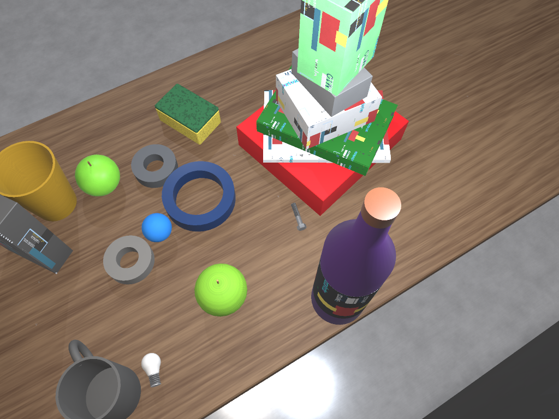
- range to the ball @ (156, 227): 64cm
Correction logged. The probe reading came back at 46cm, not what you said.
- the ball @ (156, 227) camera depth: 46cm
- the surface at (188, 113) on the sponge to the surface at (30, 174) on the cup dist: 18cm
